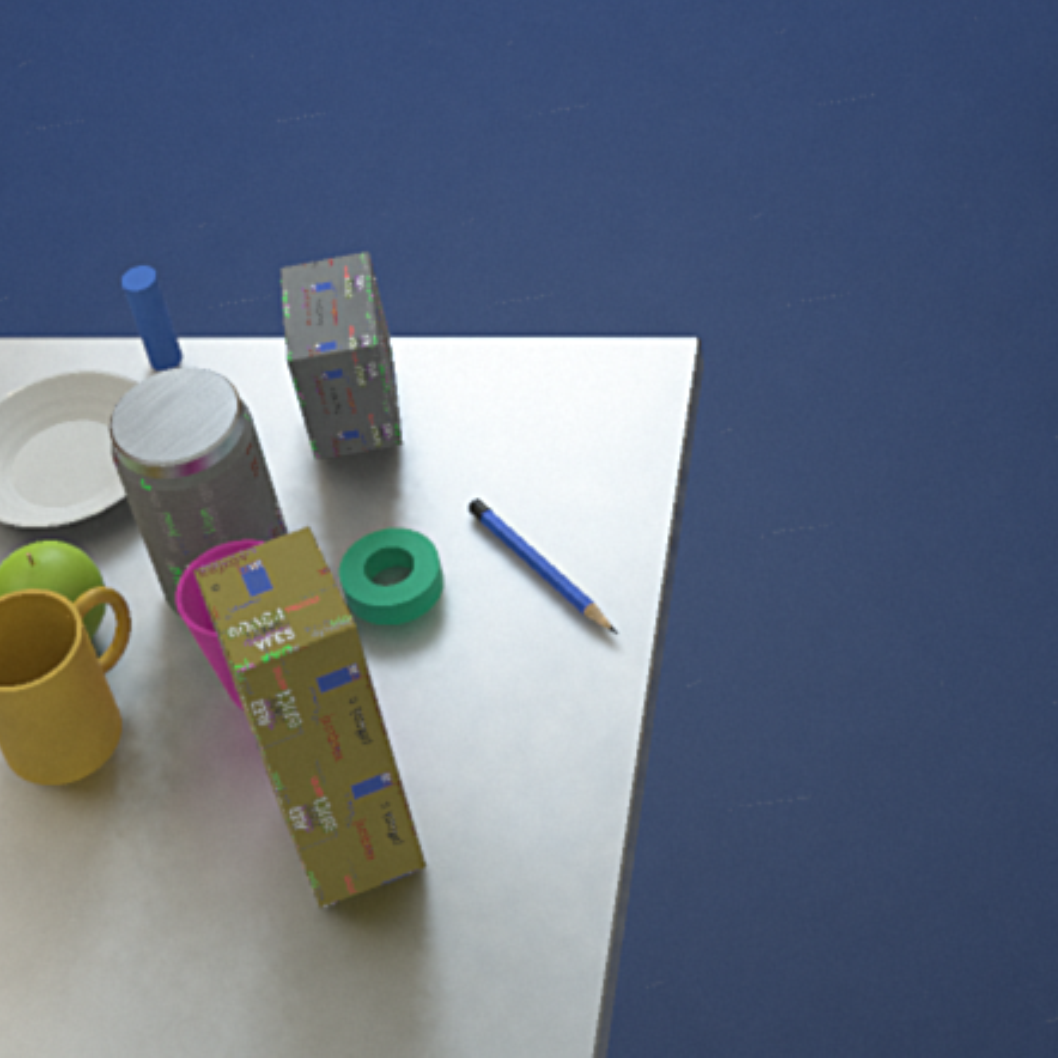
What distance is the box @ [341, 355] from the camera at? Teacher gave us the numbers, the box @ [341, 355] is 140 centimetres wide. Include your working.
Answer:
140 centimetres can't be right, so I'll go by the picture.
Real size ≈ 6.7 cm
Edge pixels: (288, 366), (391, 346)
Size in pixels = √((391 - 288)² + (366 - 346)²) = 105 px
Focal length ≈ 2450 px
Distance from the camera = focal length × real size / size in pixels = 2450 × 6.7 / 105 = 156.3 cm
